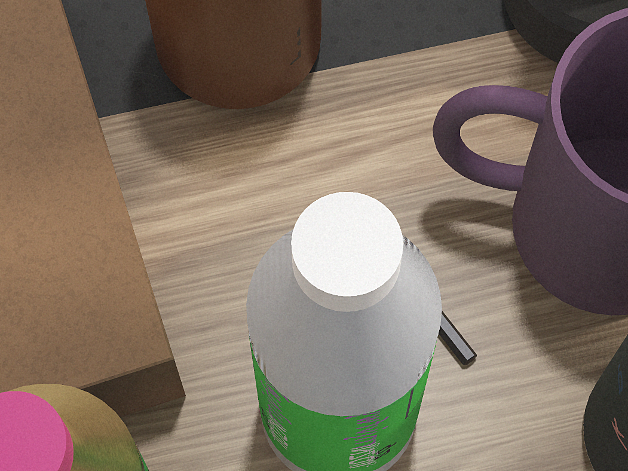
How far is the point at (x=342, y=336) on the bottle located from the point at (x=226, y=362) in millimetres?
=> 156 millimetres
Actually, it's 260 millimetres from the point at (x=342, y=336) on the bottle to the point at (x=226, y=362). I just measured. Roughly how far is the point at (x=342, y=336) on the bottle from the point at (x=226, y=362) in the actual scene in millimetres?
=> 260 millimetres
